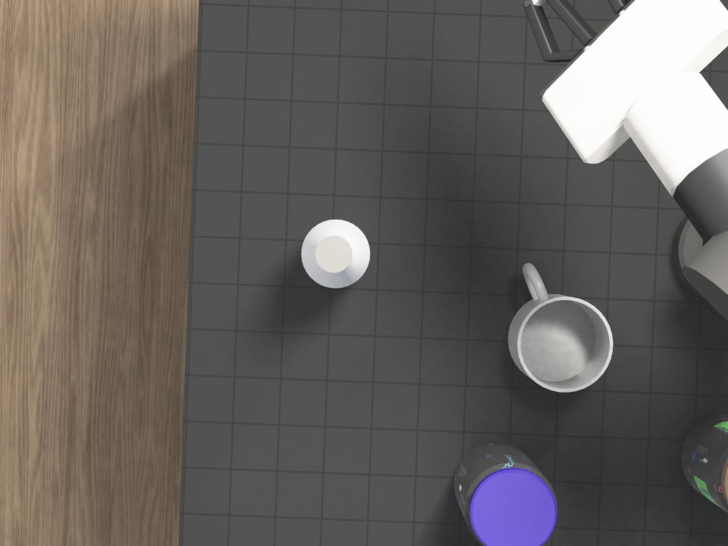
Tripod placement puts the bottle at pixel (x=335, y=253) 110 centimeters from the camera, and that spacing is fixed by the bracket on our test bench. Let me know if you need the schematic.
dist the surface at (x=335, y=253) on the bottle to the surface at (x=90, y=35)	123.1 centimeters
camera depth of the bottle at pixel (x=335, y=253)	110 centimeters
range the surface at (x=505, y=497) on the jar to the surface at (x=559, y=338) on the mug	21 centimeters
